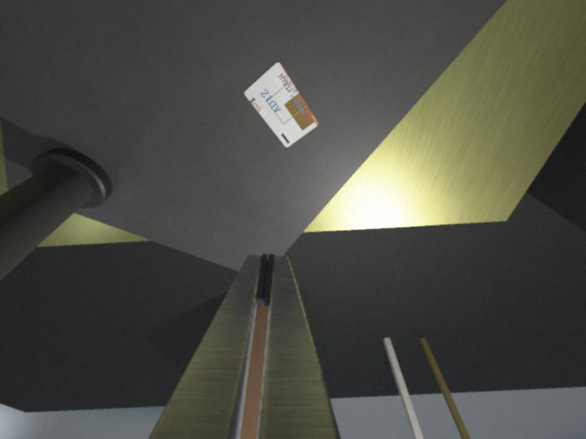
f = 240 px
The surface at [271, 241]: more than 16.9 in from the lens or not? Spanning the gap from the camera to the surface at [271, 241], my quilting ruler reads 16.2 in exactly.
No
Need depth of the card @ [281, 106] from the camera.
10.8 in
